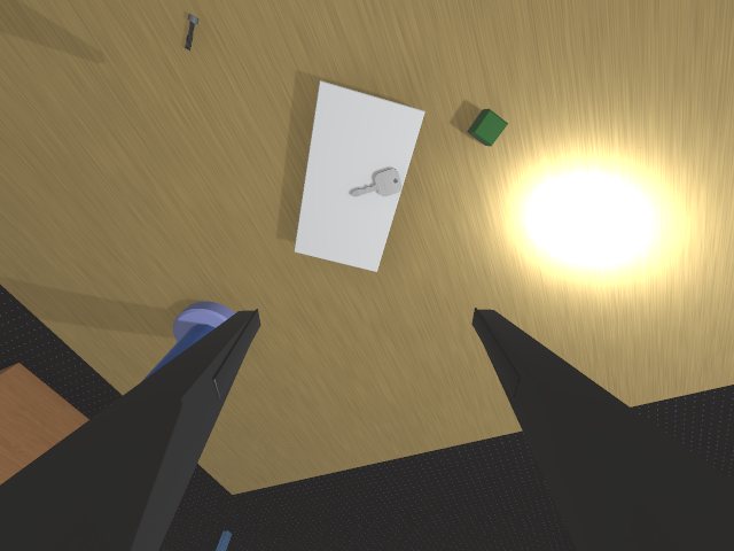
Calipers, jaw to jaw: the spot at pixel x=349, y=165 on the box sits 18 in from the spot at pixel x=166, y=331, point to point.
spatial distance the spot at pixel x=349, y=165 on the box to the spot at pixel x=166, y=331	18 in.
